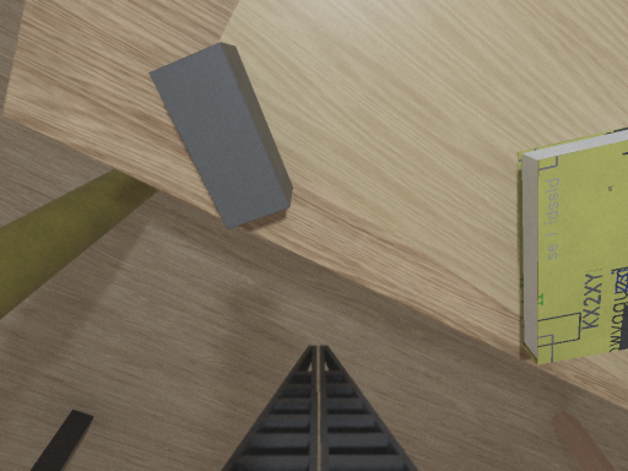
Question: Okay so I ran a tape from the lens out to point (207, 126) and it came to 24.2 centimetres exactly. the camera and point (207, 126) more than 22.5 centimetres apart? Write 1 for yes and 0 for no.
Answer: 1

